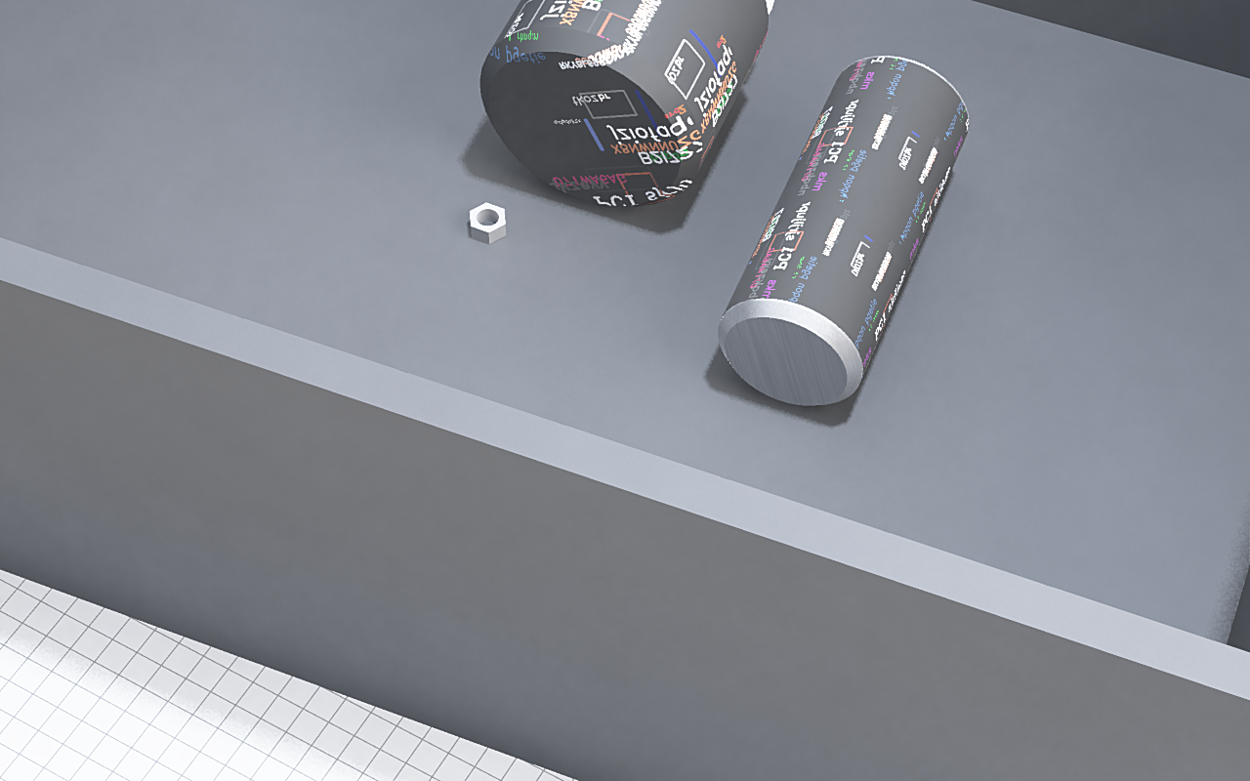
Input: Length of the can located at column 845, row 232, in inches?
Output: 5.5 inches
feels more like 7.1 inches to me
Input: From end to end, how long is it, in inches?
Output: 5.5 inches
